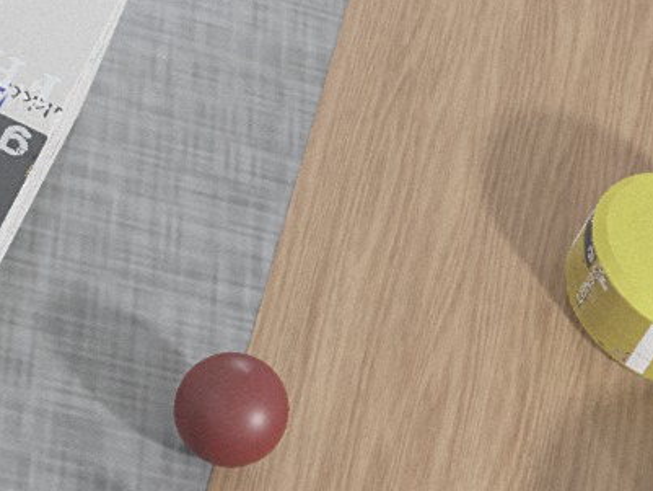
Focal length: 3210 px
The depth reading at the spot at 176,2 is 1255 mm.
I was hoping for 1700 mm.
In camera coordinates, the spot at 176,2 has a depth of 1255 mm.
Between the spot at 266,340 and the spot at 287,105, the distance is 120 mm.
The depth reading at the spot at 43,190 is 1167 mm.
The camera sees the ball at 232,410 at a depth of 1084 mm.
